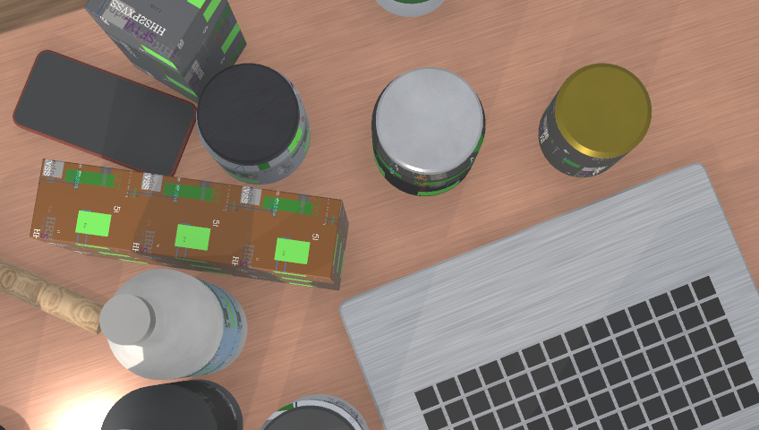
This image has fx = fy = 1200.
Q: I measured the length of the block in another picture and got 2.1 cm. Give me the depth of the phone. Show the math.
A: Actual size: about 14.8 cm
Endpoints: (24, 85), (186, 145)
Size in the image = sqrt((186 - 24)^2 + (145 - 85)^2) = 173 px
Depth = focal length * actual size / size in the image = 1200 * 14.8 / 173 = 102.7 cm
